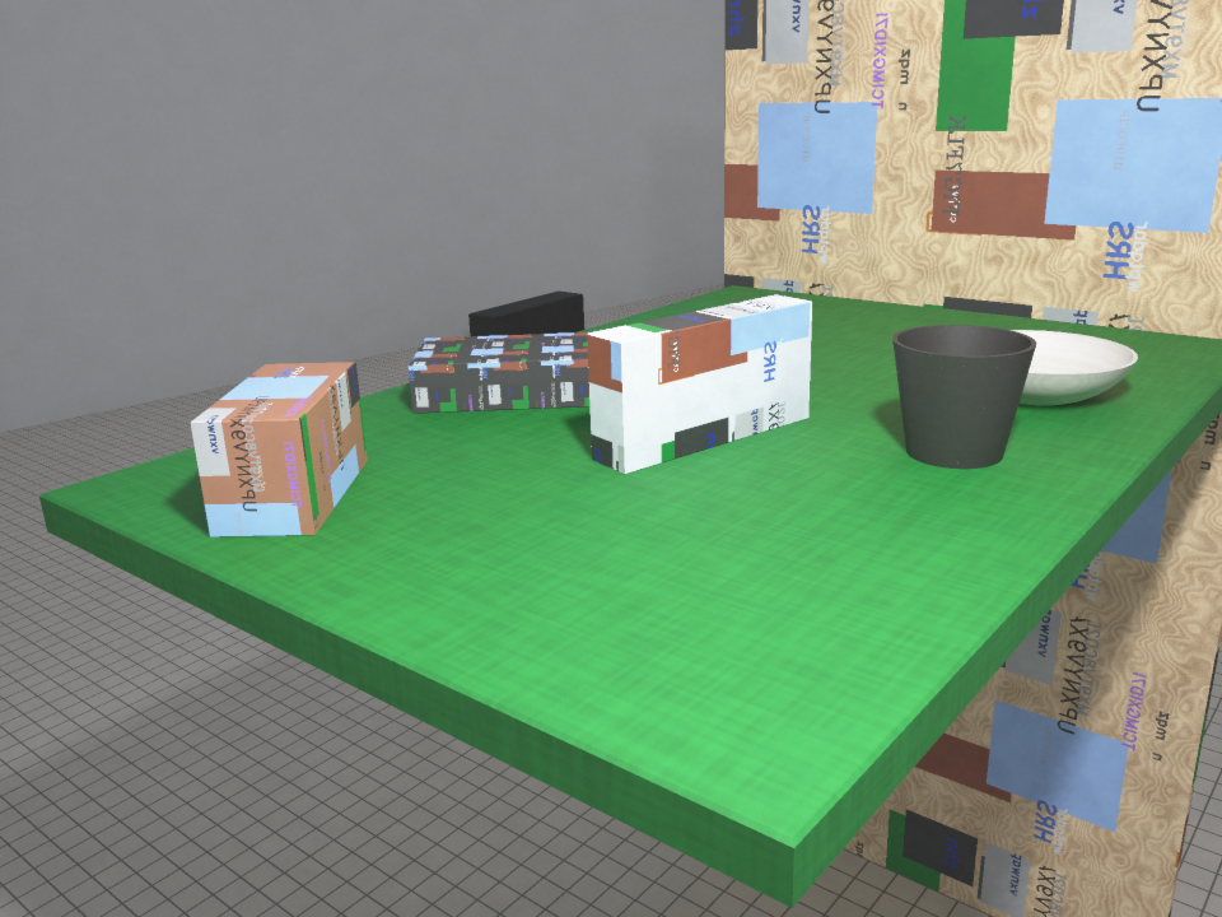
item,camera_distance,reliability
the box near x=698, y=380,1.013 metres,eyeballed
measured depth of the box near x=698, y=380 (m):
0.731
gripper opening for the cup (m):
0.074
